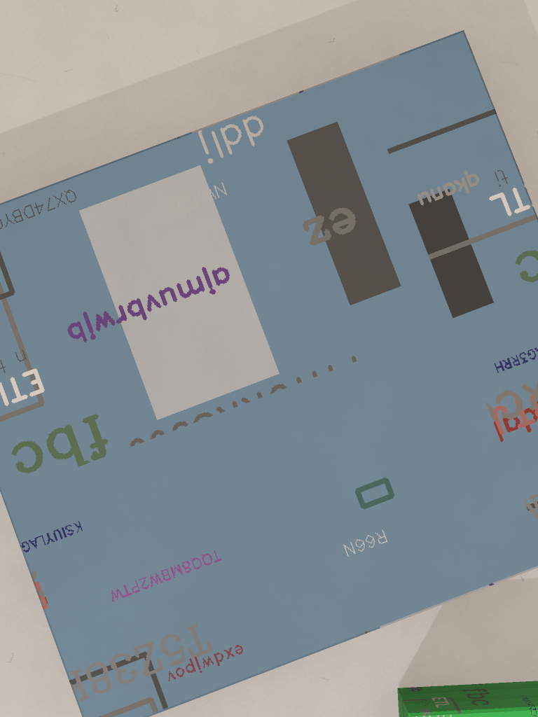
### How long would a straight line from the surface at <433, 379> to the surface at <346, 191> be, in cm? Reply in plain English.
Straight line: 6.7cm.

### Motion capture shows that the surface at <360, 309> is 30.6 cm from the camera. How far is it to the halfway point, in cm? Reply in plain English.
It works out to 15.3cm.

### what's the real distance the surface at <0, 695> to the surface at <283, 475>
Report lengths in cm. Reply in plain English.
Straight line: 12.7cm.

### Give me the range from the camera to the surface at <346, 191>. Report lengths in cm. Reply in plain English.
Depth: 30.8cm.

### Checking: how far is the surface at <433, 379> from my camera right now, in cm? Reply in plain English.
30.5cm.

